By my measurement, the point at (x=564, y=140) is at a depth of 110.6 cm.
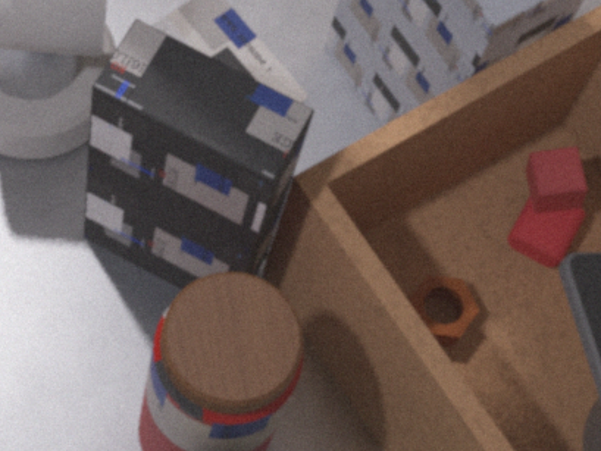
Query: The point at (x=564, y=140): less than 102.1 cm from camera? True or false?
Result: False.
